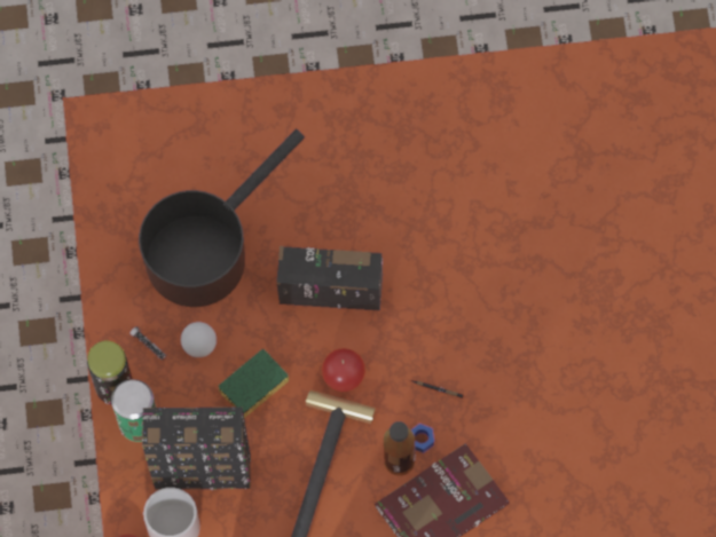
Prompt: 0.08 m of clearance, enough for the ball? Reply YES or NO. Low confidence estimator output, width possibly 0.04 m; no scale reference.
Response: YES

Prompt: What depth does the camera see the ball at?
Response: 4.61 m

